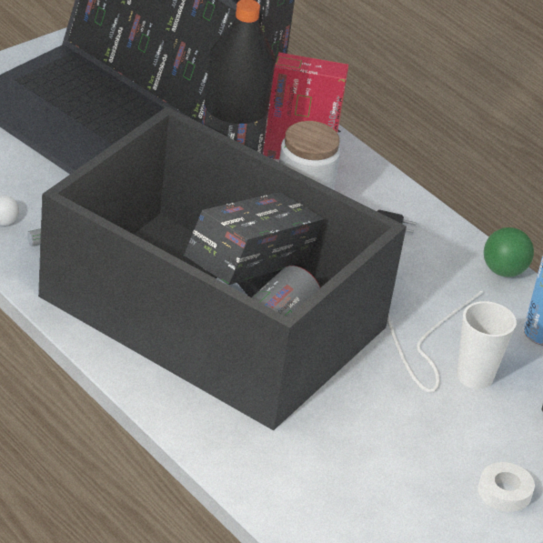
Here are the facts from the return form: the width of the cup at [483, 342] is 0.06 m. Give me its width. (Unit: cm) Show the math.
Actual span ≈ 6.0 cm (given)
So the width is 6.0 cm.
